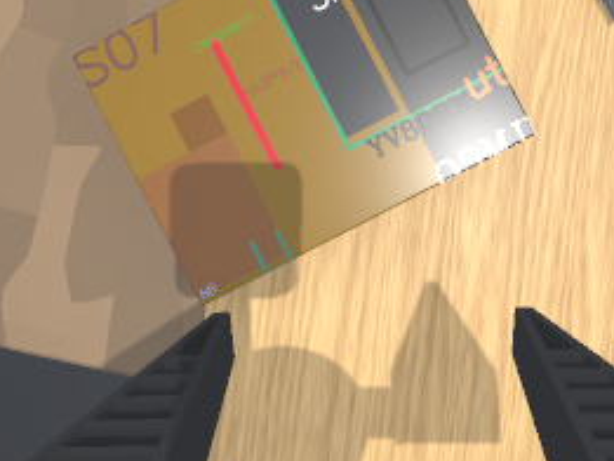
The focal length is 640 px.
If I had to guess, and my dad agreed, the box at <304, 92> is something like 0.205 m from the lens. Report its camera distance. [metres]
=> 0.225 m
